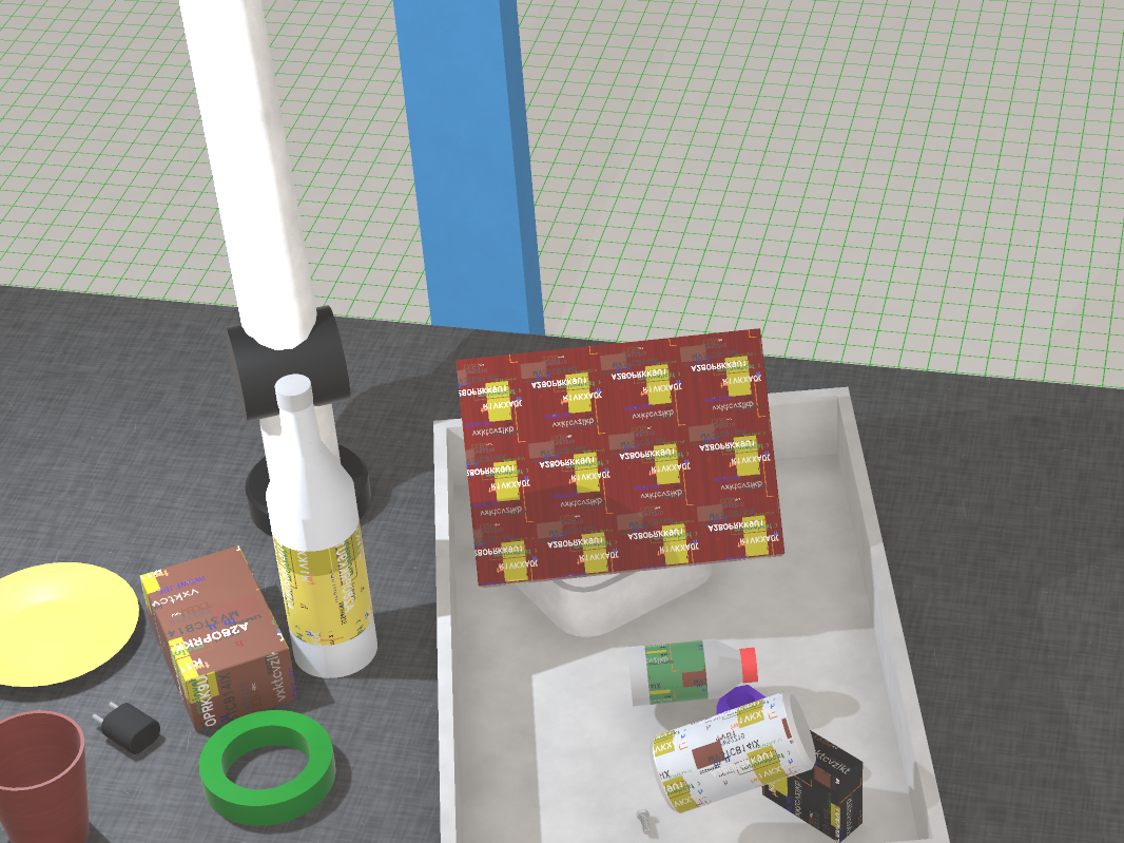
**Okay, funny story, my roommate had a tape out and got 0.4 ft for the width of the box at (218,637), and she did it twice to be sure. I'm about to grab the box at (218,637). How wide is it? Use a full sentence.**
The true width of the box at (218,637) is 0.4 ft.

